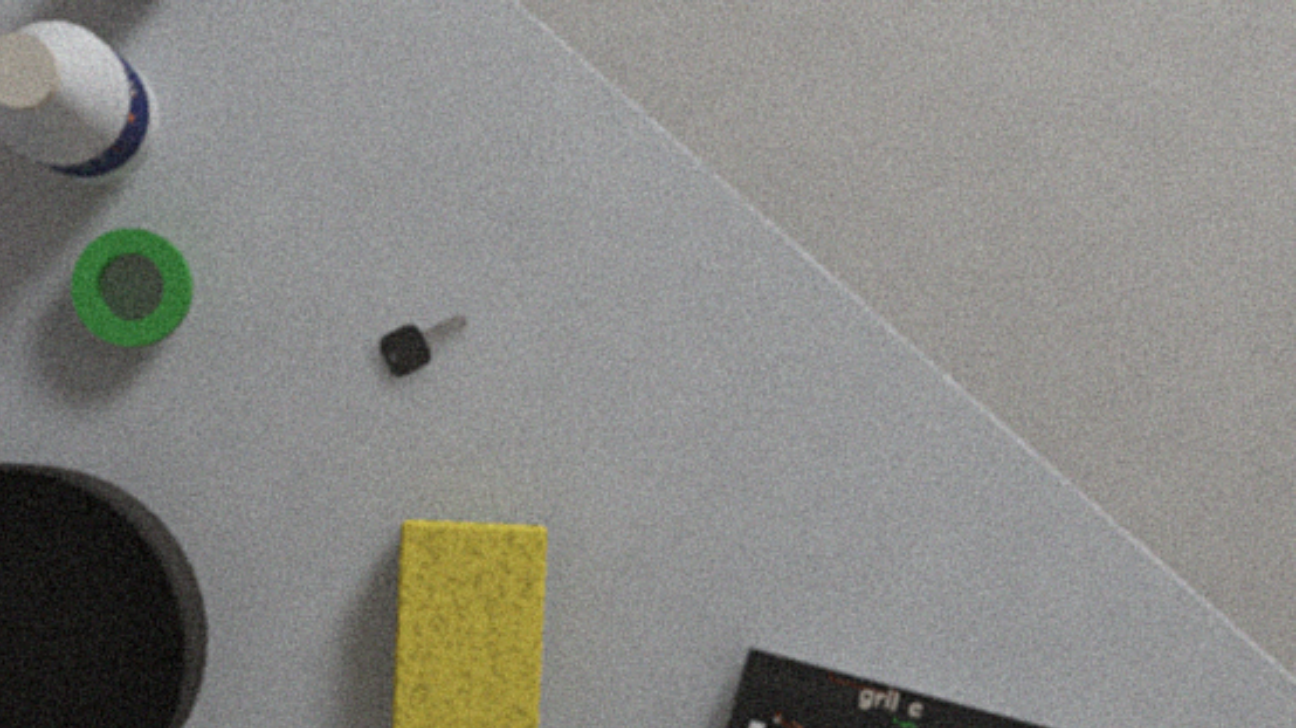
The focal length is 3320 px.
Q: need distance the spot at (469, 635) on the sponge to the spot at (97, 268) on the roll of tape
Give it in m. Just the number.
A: 0.24
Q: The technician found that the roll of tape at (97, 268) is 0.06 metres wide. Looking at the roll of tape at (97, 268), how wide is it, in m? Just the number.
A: 0.06
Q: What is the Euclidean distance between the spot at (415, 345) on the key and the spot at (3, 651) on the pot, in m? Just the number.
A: 0.26
